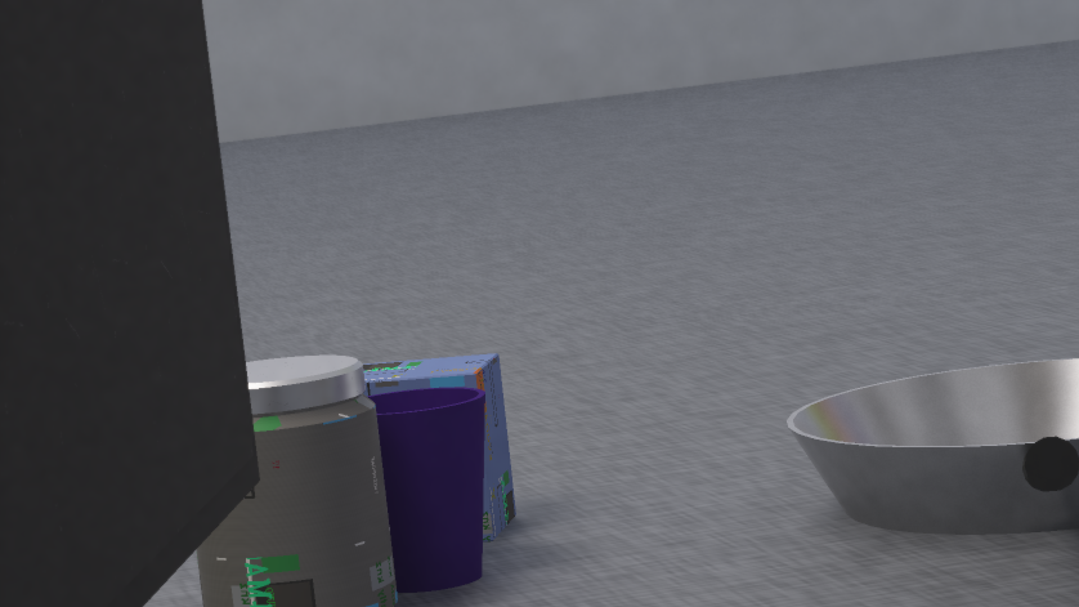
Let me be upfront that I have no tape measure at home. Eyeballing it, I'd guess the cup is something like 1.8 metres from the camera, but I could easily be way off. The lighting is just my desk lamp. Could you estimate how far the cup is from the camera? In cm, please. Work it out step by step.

Actual span ≈ 4.6 cm
Edge pixels: (386, 495), (483, 481)
Apparent span = √((483 - 386)² + (495 - 481)²) = 98 px
Focal length ≈ 3630 px
Distance = focal length × actual span / apparent span = 3630 × 4.6 / 98 = 170.4 cm
